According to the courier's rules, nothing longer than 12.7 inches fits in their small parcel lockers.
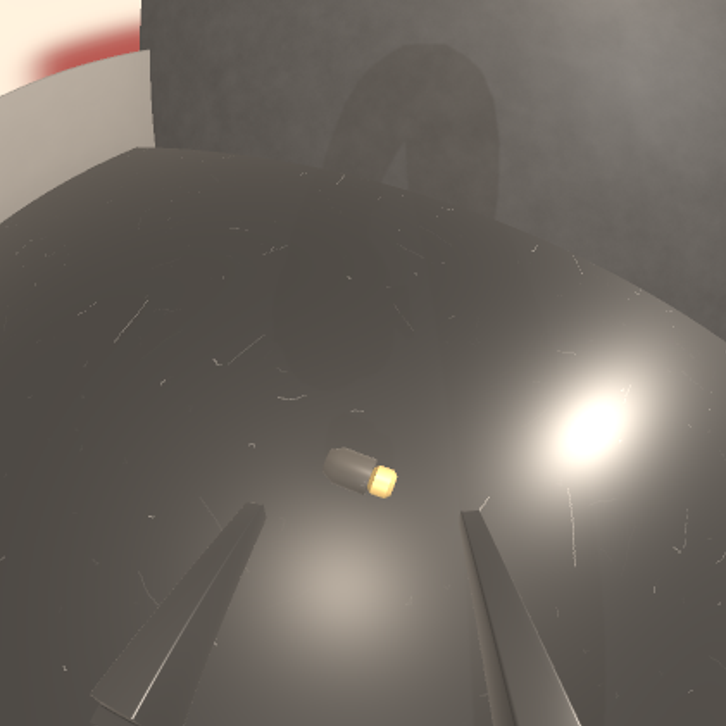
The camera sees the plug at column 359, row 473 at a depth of 7.2 inches.
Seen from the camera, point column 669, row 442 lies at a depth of 9.1 inches.
